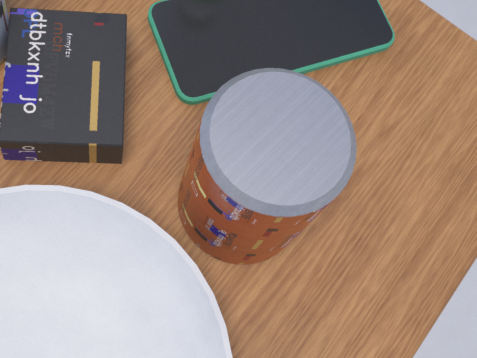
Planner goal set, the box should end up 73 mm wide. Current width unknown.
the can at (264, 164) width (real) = 71 mm
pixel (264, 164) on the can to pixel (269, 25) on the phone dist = 170 mm
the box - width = 68 mm
